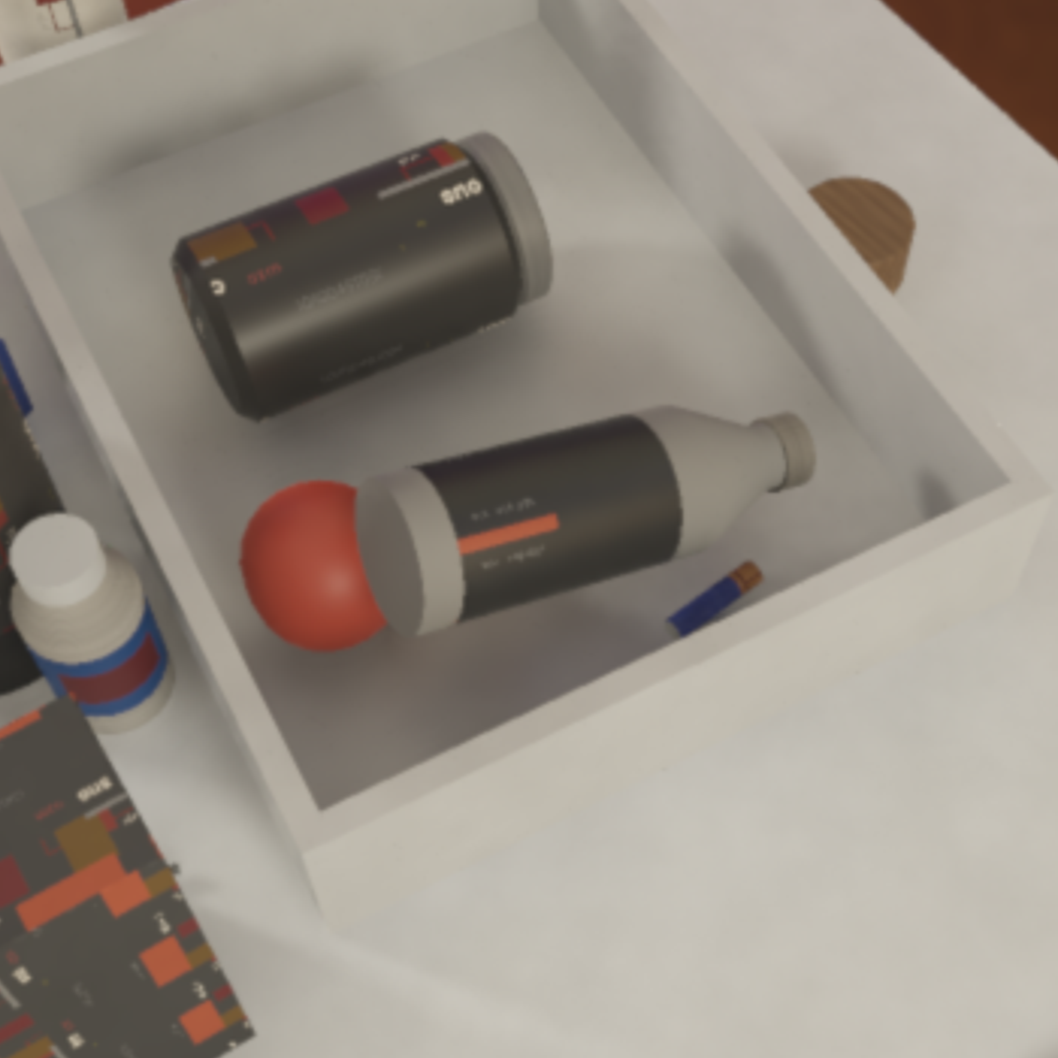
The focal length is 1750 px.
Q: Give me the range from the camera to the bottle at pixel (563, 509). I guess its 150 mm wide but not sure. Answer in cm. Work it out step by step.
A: Real size: about 5.7 cm
Endpoints: (568, 427), (607, 579)
Apparent size = sqrt((607 - 568)^2 + (579 - 427)^2) = 157 px
Depth = focal length * real size / apparent size = 1750 * 5.7 / 157 = 63.5 cm
